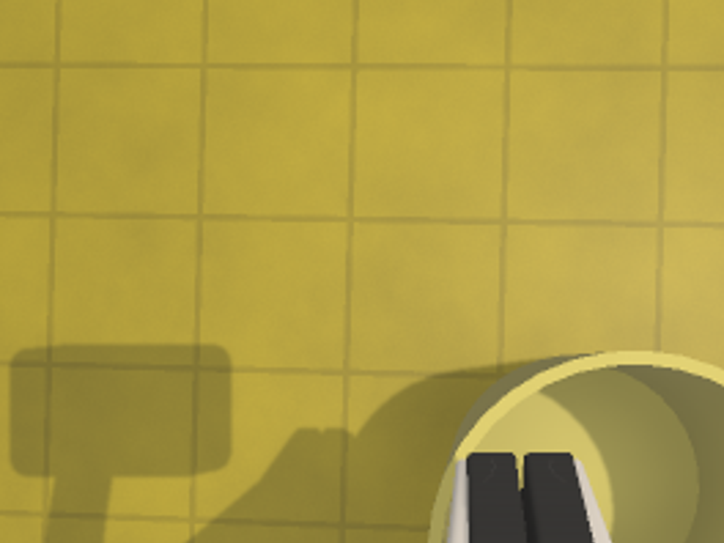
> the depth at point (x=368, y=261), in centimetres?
26.6 cm
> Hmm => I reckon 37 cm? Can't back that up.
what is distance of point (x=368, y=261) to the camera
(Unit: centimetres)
26.6 cm
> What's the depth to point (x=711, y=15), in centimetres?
25.7 cm
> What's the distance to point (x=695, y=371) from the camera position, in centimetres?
14.9 cm
